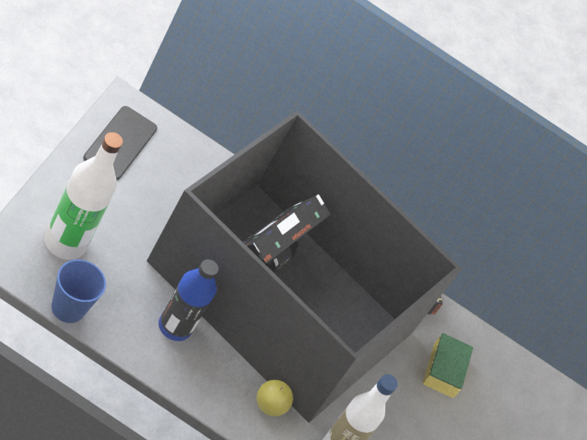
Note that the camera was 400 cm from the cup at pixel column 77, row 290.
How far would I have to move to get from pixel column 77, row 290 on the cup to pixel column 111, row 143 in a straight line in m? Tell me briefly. 0.35 m
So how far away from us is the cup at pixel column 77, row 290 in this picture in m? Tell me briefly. 4 m from the camera.
